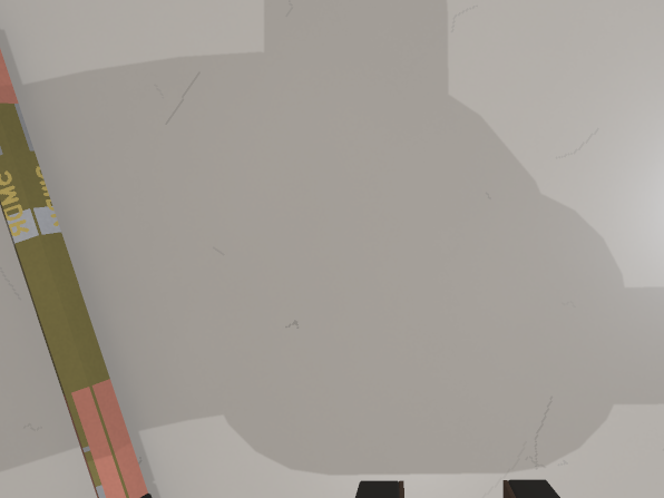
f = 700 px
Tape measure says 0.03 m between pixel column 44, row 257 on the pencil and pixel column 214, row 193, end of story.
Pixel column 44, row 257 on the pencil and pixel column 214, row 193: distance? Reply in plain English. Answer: I'll go with the given 0.03 m.
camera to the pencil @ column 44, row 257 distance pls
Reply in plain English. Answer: 0.12 m.
